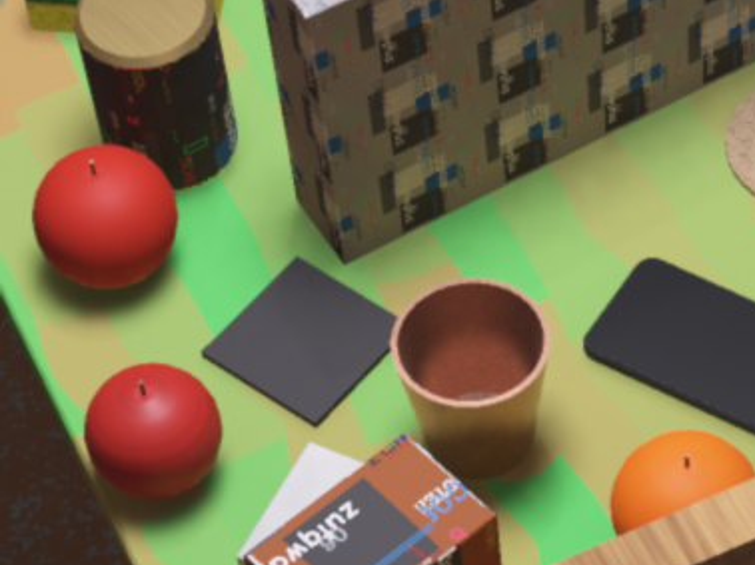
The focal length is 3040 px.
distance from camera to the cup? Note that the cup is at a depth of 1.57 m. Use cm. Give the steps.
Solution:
Depth = 157.0 cm (from the question)
Answer: 157.0 cm
